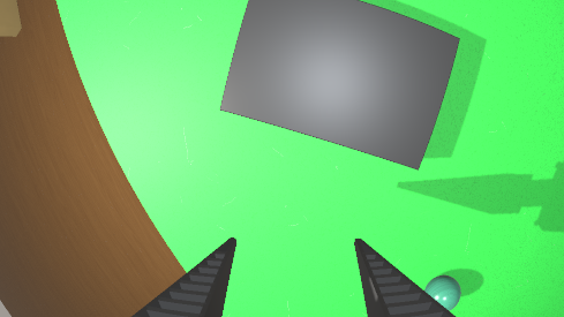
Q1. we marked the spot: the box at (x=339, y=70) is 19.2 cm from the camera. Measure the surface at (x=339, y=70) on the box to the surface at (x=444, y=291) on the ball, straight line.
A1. about 22.2 cm

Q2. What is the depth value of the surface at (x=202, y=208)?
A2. about 27.6 cm

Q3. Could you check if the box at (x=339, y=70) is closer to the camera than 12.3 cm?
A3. no

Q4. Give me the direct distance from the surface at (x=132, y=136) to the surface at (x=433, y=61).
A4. about 28.2 cm

